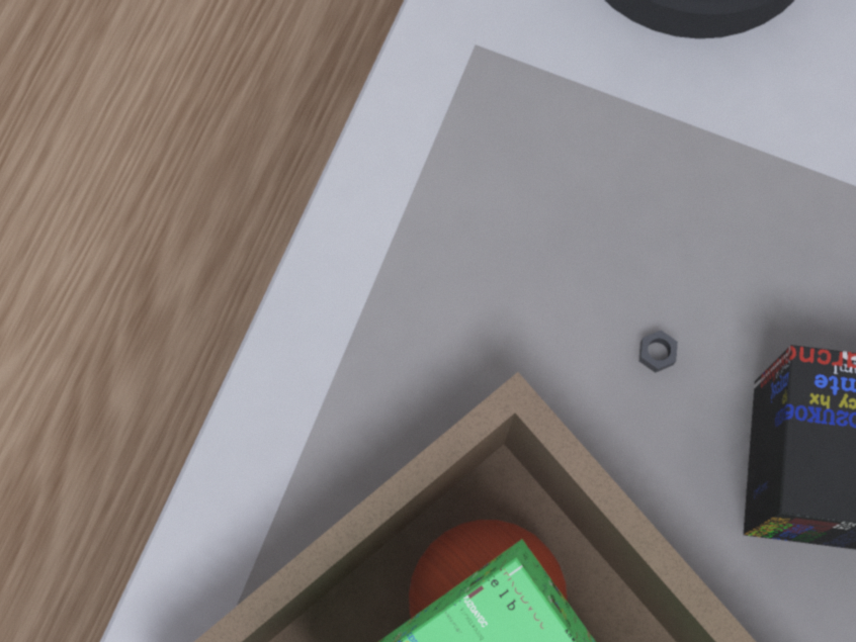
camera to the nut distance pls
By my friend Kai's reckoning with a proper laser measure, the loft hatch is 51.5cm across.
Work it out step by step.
True size ≈ 1.8 cm
Endpoints: (641, 339), (674, 363)
Size in pixels = √((674 - 641)² + (363 - 339)²) = 41 px
Focal length ≈ 1590 px
Depth = focal length × true size / size in pixels = 1590 × 1.8 / 41 = 69.8 cm
